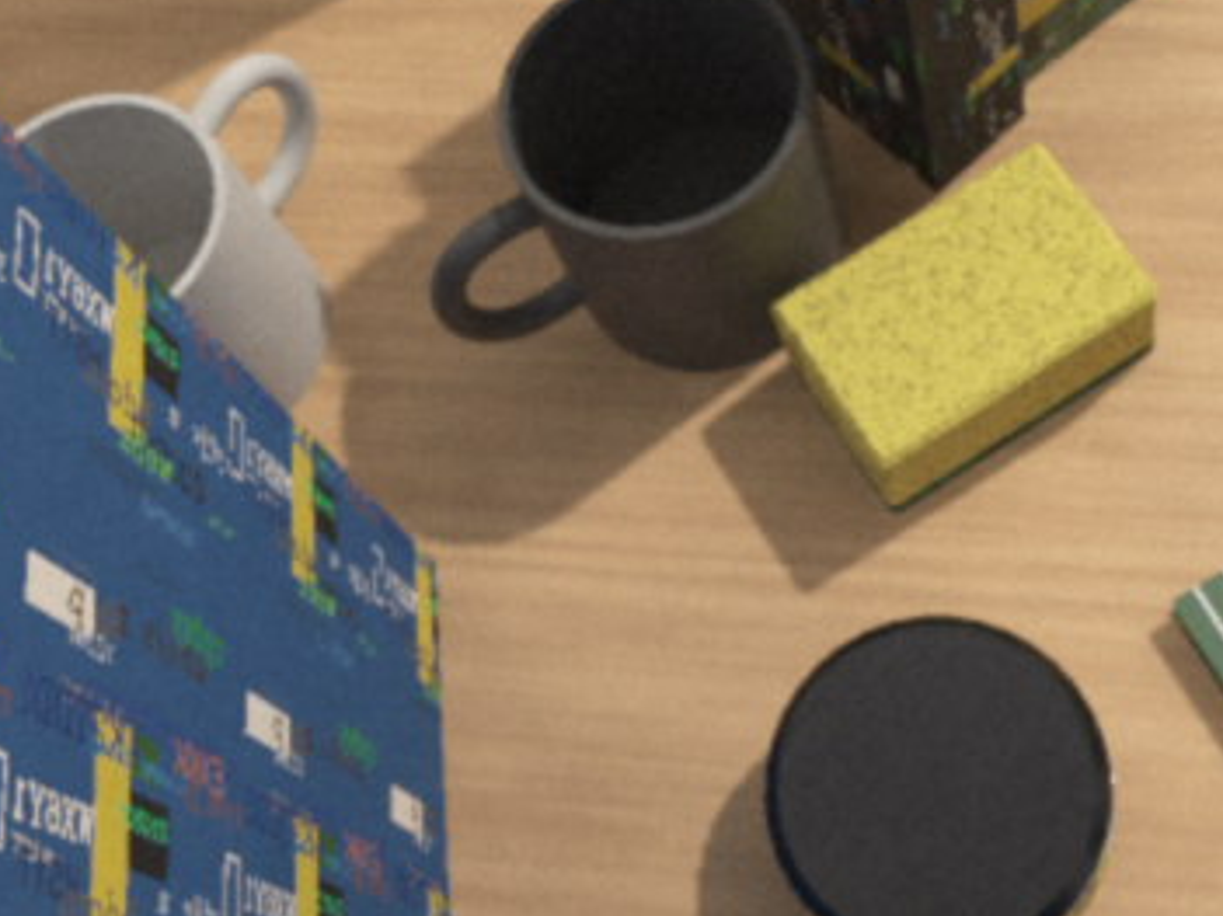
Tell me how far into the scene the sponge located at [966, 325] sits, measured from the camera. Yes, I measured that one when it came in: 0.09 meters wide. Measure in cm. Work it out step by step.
Real size: about 9.0 cm, as given
Edges: (827, 414), (1108, 234)
Apparent size = sqrt((1108 - 827)^2 + (414 - 234)^2) = 334 px
Focal length: about 2000 px
Distance from the camera = focal length * real size / apparent size = 2000 * 9.0 / 334 = 53.9 cm
